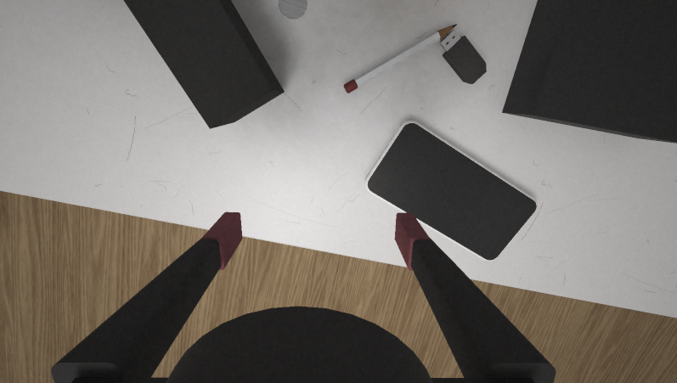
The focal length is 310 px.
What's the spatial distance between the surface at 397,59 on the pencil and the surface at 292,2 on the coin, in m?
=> 0.09 metres
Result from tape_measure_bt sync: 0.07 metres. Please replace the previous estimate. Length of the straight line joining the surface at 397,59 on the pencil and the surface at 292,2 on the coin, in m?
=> 0.07 metres
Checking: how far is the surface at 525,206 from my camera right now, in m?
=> 0.22 metres
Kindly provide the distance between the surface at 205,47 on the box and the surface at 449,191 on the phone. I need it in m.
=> 0.17 metres
